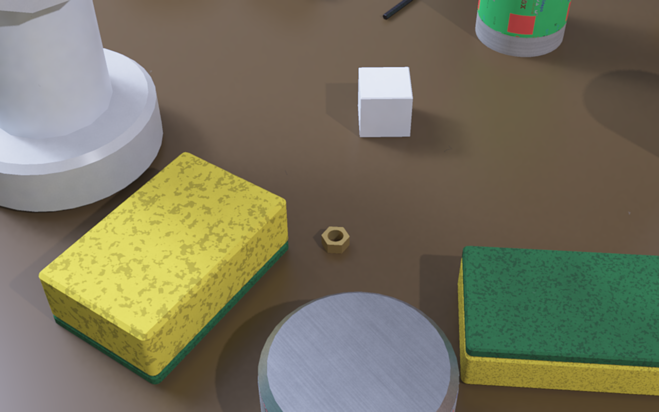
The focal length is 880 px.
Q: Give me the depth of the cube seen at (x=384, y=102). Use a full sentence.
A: The cube seen at (x=384, y=102) is at a depth of 51 cm.
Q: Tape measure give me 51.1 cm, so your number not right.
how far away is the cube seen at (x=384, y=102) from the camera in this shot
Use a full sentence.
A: Seen from the camera, the cube seen at (x=384, y=102) lies at a depth of 51.1 cm.
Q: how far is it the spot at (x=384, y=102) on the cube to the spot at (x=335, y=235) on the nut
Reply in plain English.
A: Straight-line distance, the spot at (x=384, y=102) on the cube to the spot at (x=335, y=235) on the nut: 9.1 cm.
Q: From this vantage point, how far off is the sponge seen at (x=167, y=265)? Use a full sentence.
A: Relative to the camera, the sponge seen at (x=167, y=265) sits at a depth of 41 cm.
